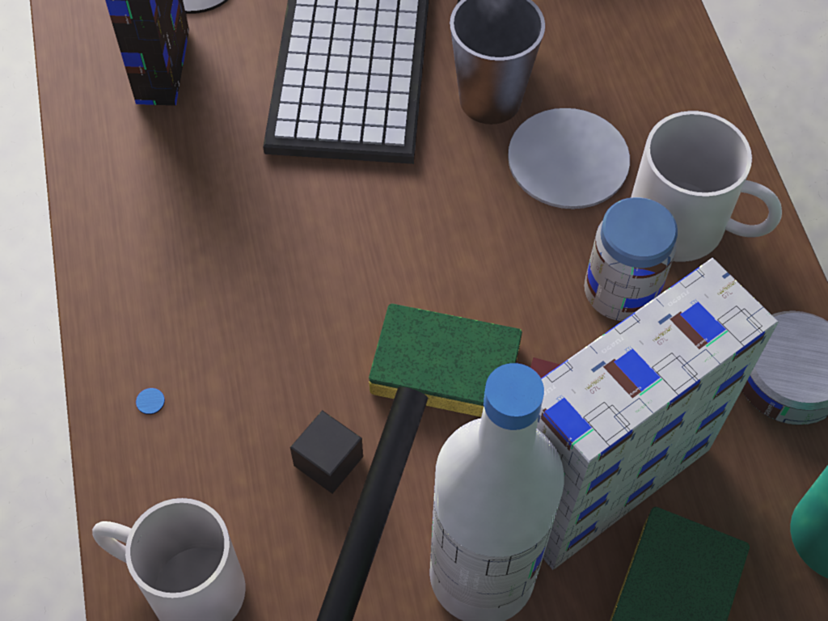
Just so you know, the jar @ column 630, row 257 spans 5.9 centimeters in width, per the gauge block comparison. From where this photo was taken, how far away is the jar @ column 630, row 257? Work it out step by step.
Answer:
Actual size = 5.9 cm (from the question)
Endpoints: (593, 246), (668, 271)
Size in the image = √((668 - 593)² + (271 - 246)²) = 79 px
Focal length ≈ 1240 px
Distance = focal length · actual size / size in the image = 1240 · 5.9 / 79 = 92.6 cm
